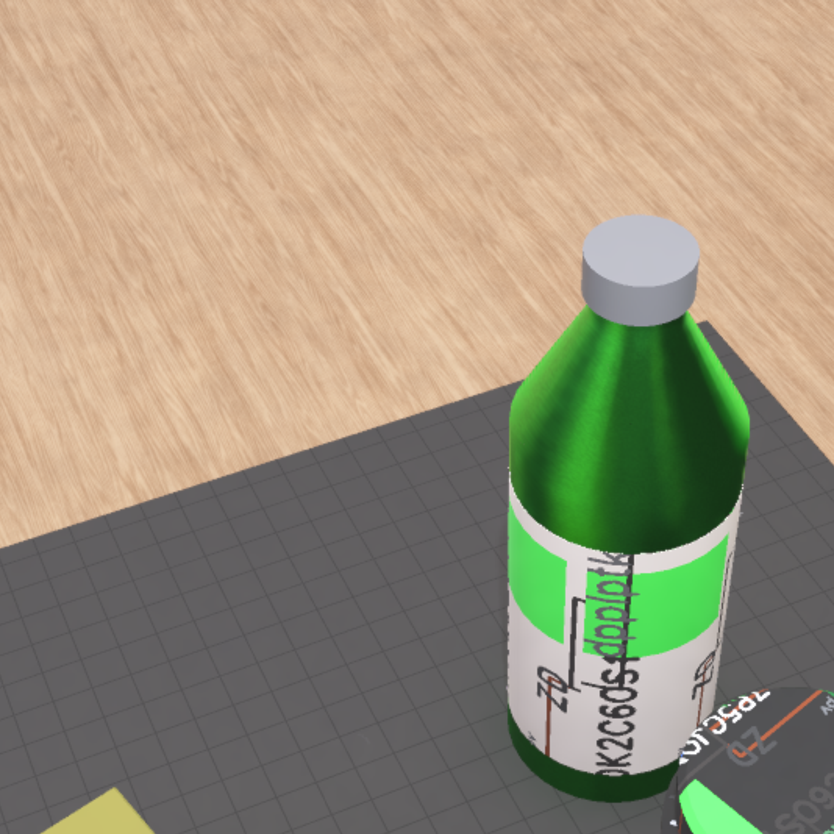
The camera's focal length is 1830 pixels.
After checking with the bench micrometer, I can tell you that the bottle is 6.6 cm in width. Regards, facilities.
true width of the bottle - 6.6 cm
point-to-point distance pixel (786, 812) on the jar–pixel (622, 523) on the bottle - 9.1 cm
